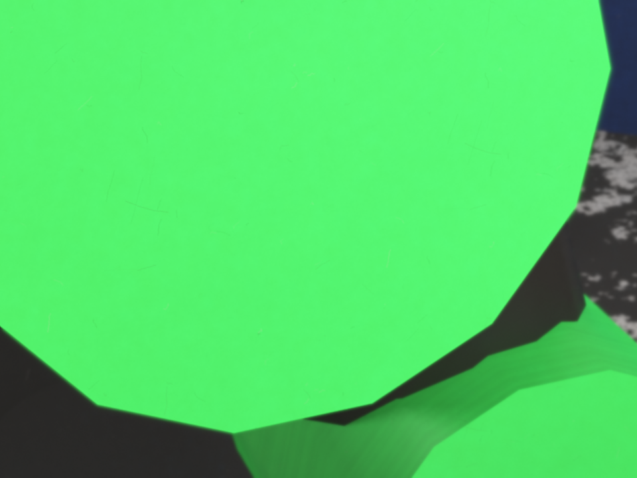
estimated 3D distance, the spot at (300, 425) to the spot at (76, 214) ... 20.4 cm
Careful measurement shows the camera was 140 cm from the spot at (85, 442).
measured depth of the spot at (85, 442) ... 140 cm
